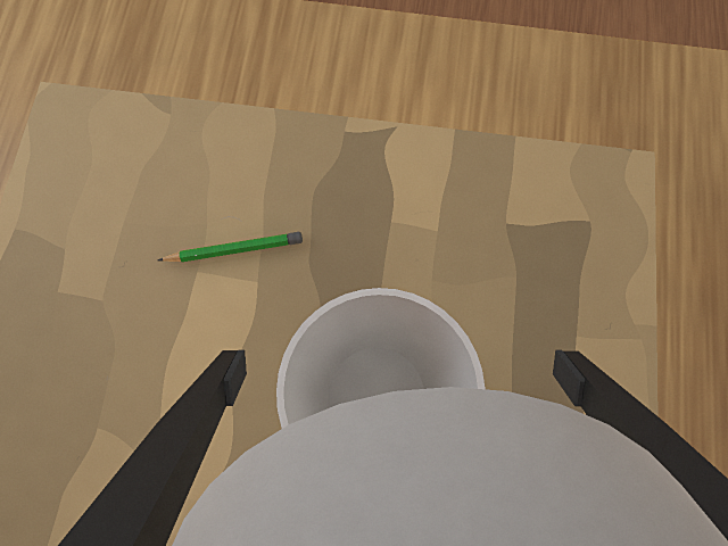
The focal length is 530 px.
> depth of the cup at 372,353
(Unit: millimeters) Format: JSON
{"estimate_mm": 305}
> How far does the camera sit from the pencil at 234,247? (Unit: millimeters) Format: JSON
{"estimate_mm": 319}
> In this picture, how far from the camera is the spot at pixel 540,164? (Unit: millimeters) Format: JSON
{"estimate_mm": 340}
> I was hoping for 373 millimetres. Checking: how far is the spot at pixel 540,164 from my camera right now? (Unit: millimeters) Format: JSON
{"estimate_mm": 340}
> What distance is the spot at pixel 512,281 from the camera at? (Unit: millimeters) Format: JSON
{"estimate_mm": 320}
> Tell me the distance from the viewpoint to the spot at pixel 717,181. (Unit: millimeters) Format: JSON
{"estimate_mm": 337}
